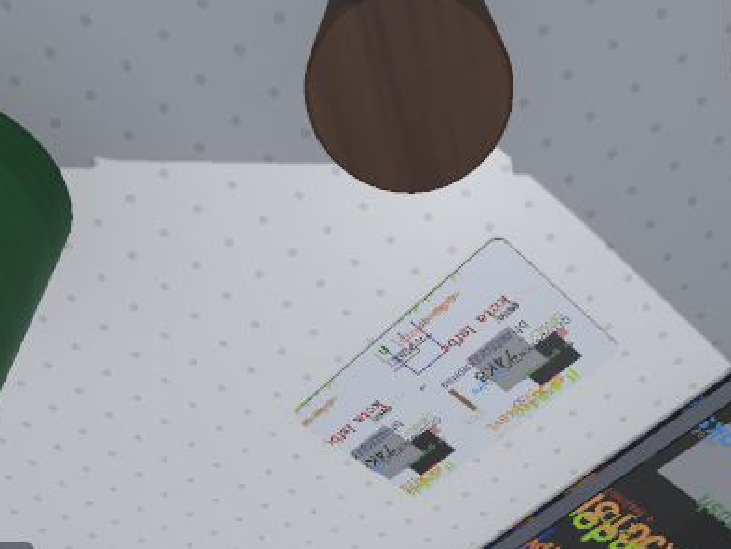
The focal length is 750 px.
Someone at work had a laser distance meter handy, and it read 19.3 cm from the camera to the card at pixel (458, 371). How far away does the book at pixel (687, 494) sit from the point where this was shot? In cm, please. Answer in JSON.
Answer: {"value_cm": 20.2}
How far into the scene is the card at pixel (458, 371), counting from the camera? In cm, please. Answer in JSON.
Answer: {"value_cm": 19.3}
